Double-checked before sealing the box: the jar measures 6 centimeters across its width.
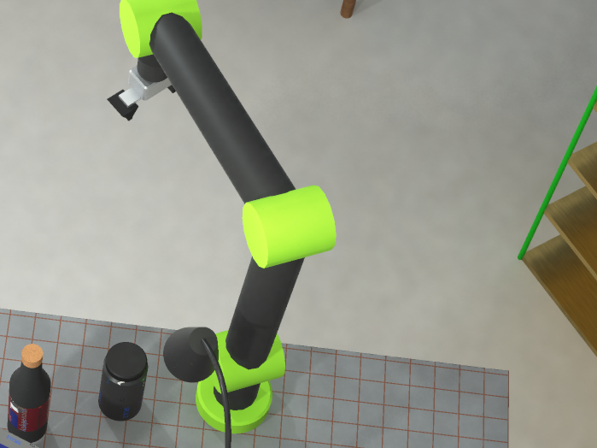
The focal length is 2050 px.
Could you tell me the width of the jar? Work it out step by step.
Real size ≈ 6.0 cm, as given
Answer: 6.0 cm
